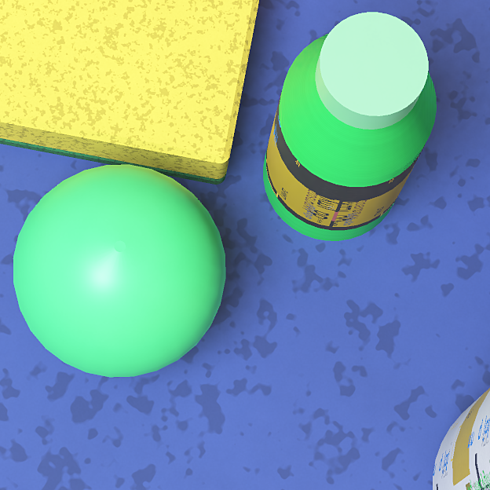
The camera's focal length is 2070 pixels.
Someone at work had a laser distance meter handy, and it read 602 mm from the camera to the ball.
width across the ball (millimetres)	63
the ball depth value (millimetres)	602
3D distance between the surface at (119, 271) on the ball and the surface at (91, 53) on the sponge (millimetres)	86
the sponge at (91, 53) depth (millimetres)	656
